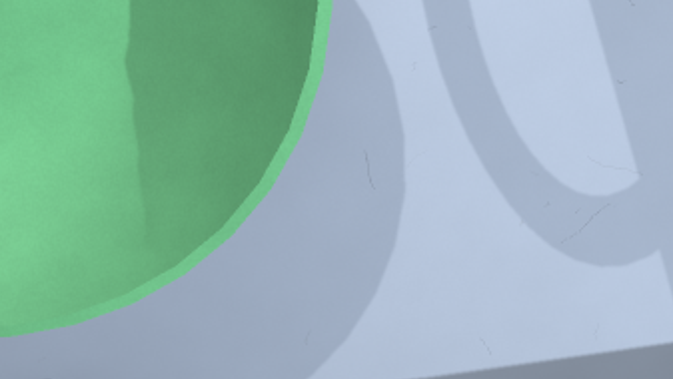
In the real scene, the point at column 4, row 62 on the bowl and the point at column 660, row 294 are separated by 18.6 centimeters, point to point.
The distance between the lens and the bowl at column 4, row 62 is 26.9 centimeters.
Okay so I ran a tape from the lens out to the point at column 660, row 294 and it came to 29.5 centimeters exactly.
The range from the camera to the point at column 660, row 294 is 29.5 centimeters.
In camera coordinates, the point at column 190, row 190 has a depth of 24.7 centimeters.
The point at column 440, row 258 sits 28.9 centimeters from the camera.
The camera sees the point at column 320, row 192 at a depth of 28 centimeters.
